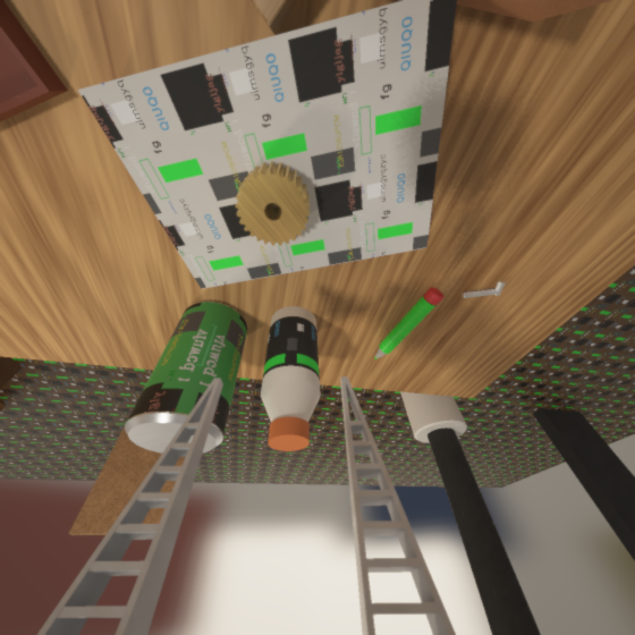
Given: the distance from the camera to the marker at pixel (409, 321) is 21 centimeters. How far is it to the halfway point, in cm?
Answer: 10.5 centimeters
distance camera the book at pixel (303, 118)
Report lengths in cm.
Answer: 10.7 centimeters
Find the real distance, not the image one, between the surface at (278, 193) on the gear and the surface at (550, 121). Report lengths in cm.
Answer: 14.7 centimeters
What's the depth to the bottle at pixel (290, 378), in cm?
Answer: 15.7 centimeters
